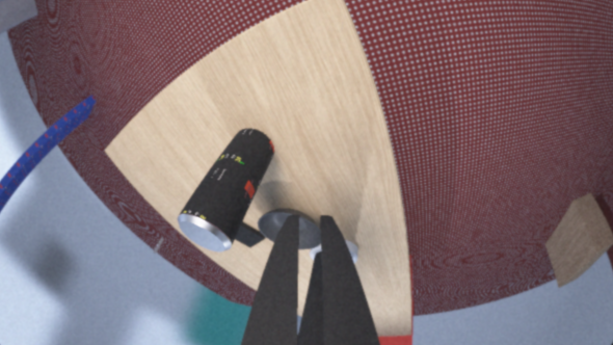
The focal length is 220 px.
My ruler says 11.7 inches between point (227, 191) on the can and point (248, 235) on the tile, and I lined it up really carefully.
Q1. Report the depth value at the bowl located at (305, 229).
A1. ~16.2 inches

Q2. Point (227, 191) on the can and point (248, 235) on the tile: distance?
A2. 11.7 inches

